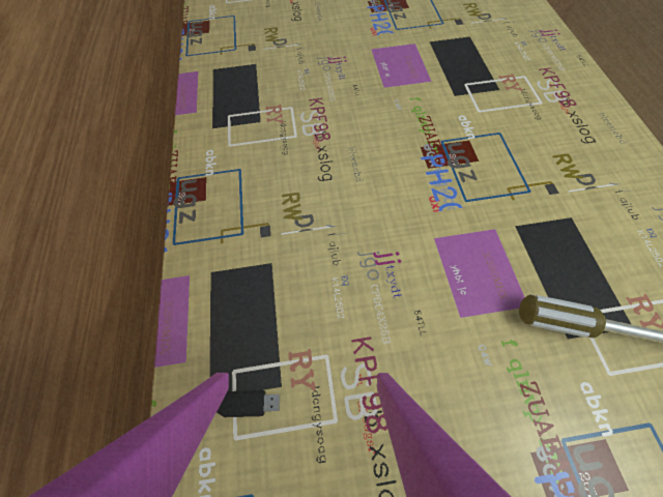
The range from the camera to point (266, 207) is 34.6 cm.
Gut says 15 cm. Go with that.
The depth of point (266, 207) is 34.6 cm.
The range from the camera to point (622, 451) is 24.2 cm.
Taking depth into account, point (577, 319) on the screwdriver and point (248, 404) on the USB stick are 26.7 cm apart.
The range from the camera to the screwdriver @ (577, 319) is 25.9 cm.
